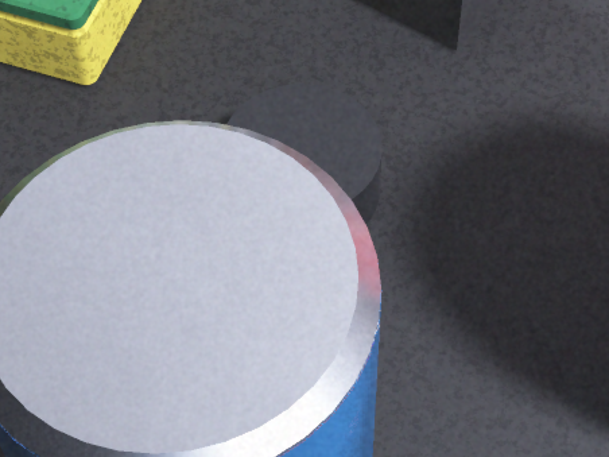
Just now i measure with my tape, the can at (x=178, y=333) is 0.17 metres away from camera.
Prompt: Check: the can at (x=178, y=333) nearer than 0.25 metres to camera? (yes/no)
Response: yes

